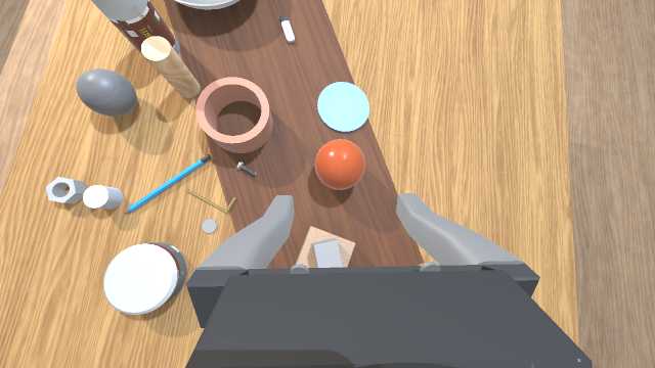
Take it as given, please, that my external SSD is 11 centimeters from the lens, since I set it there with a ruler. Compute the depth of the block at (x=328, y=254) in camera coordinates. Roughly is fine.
about 30 centimeters
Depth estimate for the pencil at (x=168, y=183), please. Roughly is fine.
about 34 centimeters
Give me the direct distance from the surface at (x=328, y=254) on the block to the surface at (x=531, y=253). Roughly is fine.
about 36 centimeters
